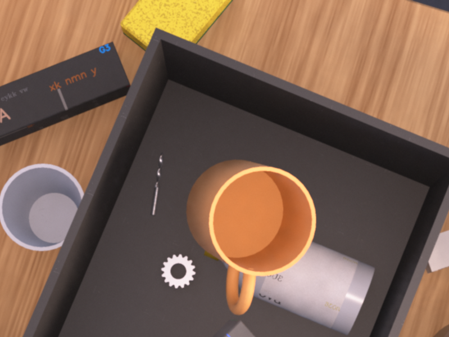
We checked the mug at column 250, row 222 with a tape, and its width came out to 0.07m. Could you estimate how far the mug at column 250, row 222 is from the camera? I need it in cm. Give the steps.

True span ~ 7.0 cm, as given
Edge pixels: (206, 250), (311, 198)
Span in the image = sqrt((311 - 206)**2 + (250 - 198)**2) = 117 px
Focal length ~ 1550 px
Distance from the camera = focal length * true span / span in the image = 1550 * 7.0 / 117 = 92.7 cm
